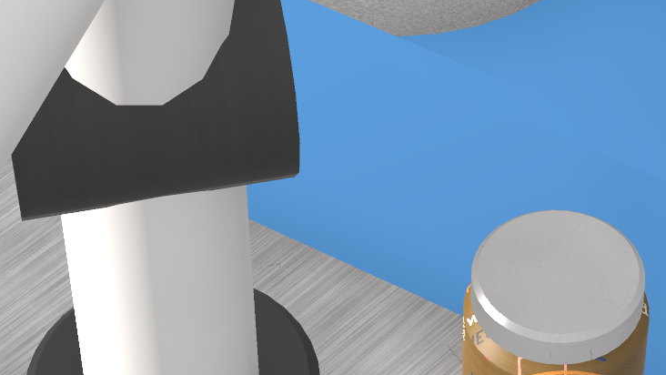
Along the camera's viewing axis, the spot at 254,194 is 42 inches out.
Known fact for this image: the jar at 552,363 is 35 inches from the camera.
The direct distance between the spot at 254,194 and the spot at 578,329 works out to 9 inches.
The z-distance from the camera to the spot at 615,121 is 44 inches.
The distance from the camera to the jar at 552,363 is 35 inches.
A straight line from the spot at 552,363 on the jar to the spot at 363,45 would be 6 inches long.
